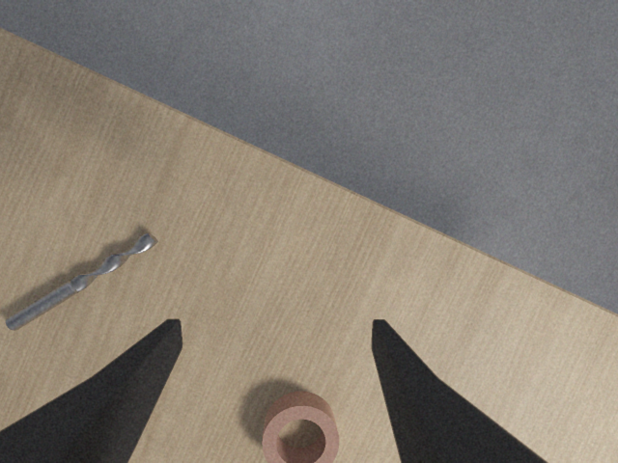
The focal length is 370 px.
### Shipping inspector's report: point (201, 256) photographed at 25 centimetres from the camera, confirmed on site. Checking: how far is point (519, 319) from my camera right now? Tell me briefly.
26.7 centimetres.

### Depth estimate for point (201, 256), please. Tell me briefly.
I'll go with the given 25 centimetres.

